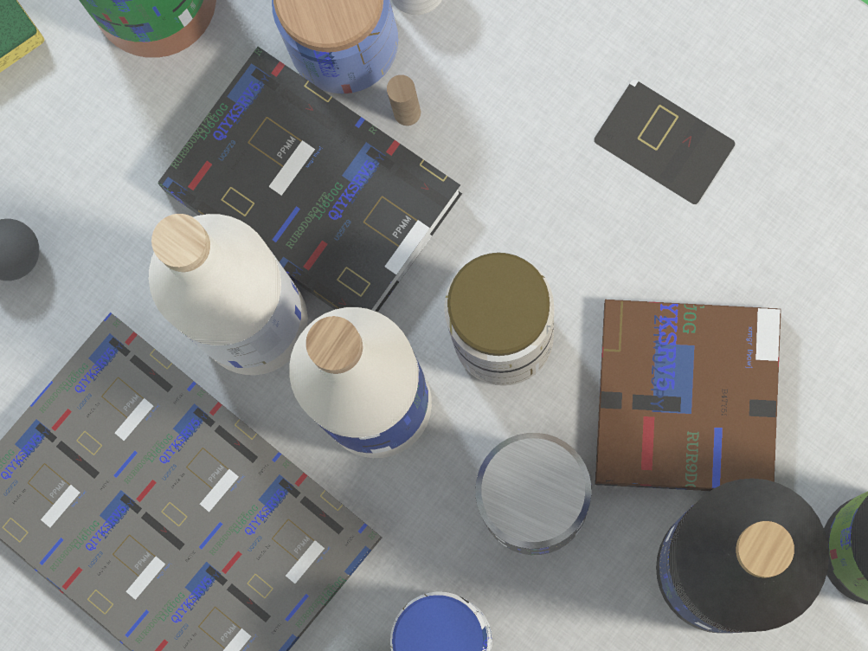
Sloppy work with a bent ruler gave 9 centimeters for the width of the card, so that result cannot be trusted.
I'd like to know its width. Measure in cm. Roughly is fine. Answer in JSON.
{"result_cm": 5}

